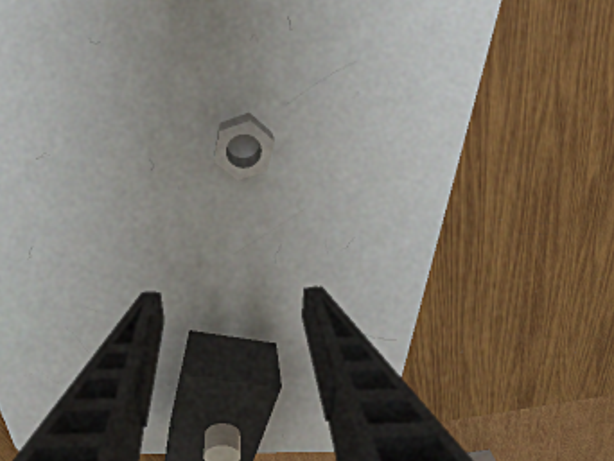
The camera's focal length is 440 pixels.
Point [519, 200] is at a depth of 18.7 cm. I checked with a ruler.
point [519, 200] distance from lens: 18.7 cm
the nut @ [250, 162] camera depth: 15.4 cm
